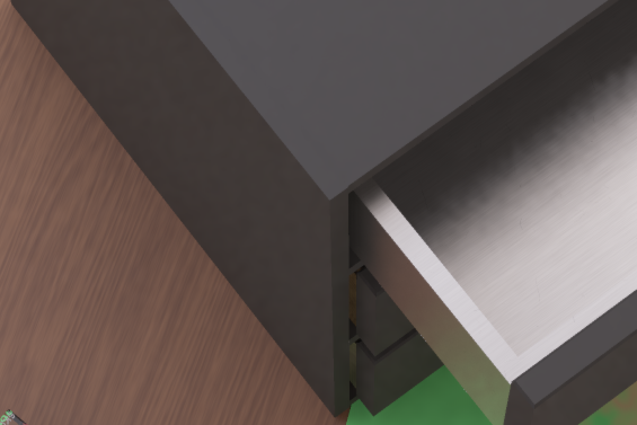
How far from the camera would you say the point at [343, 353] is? The camera is 114.6cm from the point at [343, 353].
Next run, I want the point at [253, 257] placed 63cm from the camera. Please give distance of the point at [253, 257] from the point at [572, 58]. It comes to 16.6cm.
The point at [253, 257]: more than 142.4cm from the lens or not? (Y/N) N
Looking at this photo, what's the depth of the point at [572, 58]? Looks like 107.4cm.
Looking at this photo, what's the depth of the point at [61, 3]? I'd estimate 117.9cm.
